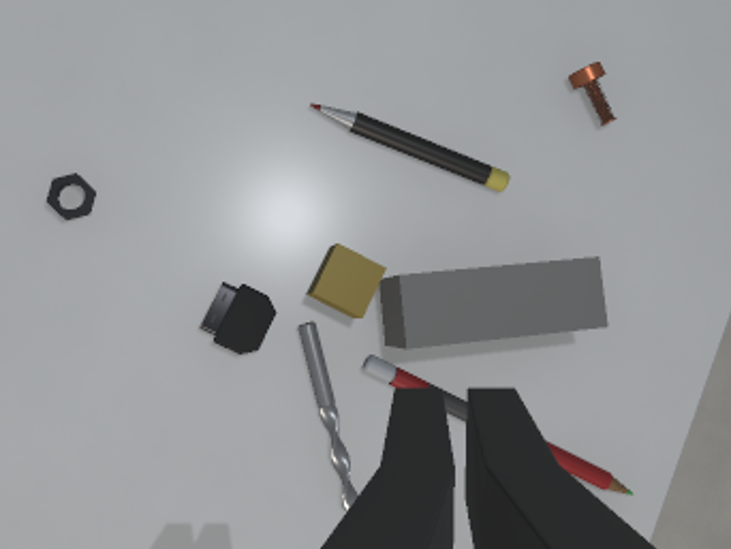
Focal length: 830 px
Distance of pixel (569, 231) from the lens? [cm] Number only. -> 37.1
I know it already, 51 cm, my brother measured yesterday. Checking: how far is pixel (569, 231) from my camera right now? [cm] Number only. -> 51
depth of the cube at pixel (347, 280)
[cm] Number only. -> 45.2
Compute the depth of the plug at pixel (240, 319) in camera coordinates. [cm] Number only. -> 45.7
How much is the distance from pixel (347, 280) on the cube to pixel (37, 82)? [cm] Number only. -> 20.4
